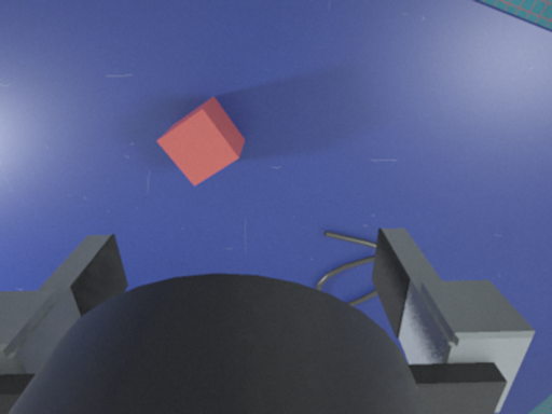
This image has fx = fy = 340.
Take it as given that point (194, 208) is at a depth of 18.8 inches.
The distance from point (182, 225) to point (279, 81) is 9.6 inches.
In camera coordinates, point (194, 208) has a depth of 18.8 inches.
